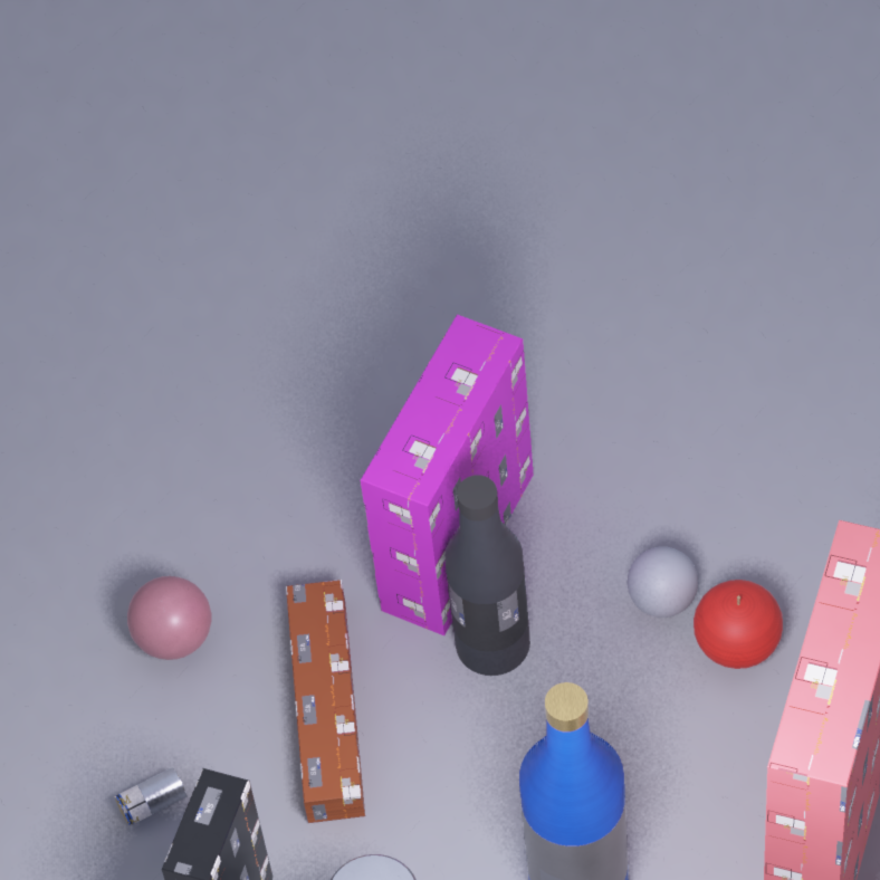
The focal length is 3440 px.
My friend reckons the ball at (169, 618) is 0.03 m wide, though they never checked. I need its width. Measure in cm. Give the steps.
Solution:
Distance from the camera ≈ 271.5 cm
Opposite edges: (127, 618), (210, 618)
Size in the image = 210 - 127 = 83 px
Actual size = distance from the camera × size in the image / focal length = 271.5 × 83 / 3440 = 6.6 cm
